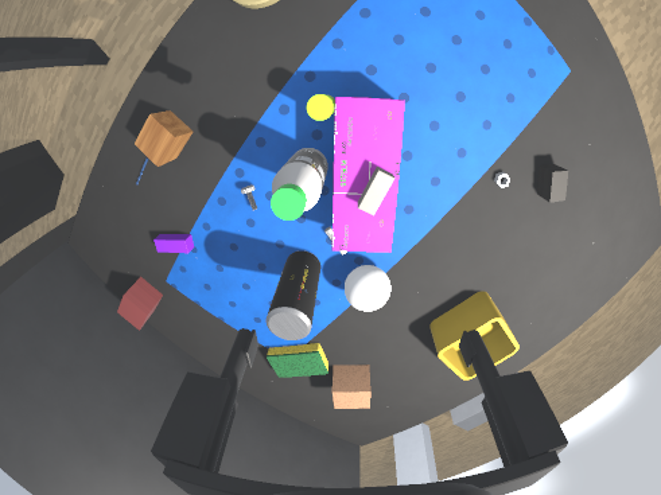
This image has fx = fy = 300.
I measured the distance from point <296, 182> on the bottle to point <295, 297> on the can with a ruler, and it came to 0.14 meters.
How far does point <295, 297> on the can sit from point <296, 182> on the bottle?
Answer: 0.14 meters
